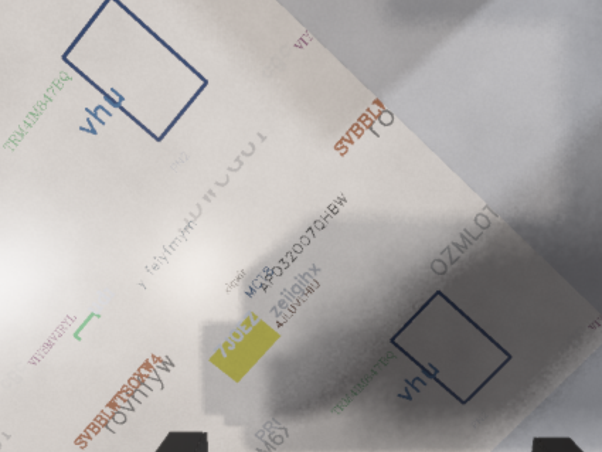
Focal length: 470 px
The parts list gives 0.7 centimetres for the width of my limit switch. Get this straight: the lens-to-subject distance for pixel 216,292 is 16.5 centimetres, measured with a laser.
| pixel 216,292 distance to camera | 16.5 centimetres. |
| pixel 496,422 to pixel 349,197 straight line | 10.2 centimetres. |
